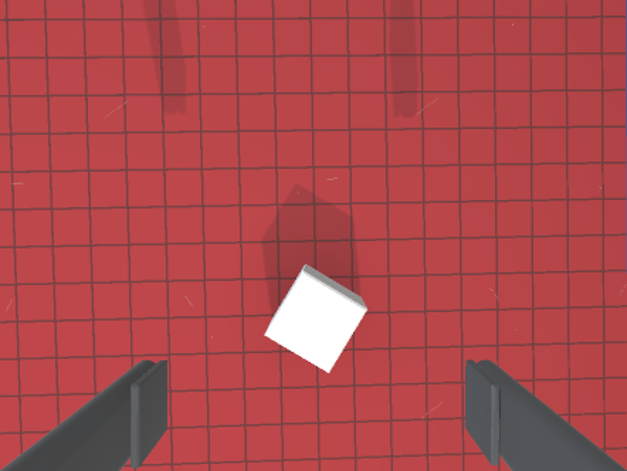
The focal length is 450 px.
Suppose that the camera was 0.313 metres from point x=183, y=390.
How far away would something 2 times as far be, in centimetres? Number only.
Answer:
62.6
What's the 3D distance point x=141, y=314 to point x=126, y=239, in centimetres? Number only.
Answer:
5.1
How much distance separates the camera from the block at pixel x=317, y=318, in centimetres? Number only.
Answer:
26.6
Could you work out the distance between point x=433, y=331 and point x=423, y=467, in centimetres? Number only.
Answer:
9.5
